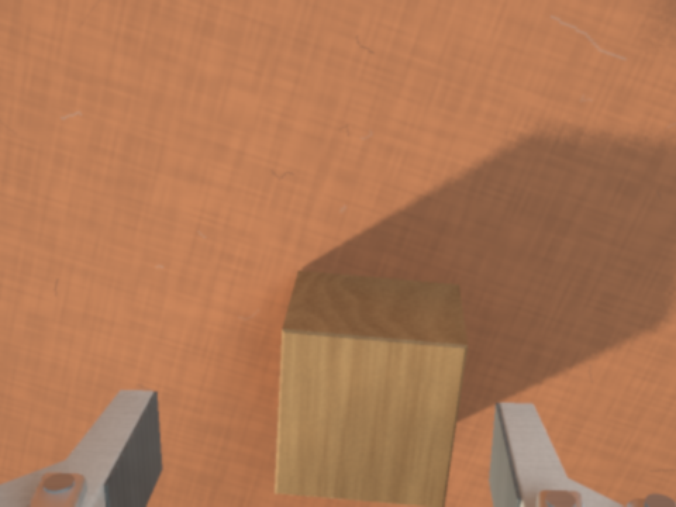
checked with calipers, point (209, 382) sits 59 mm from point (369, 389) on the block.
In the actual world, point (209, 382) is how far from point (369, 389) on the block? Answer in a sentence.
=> As the crow flies, point (369, 389) on the block to point (209, 382) is 59 mm.
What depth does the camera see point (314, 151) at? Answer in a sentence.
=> Point (314, 151) sits 206 mm from the camera.
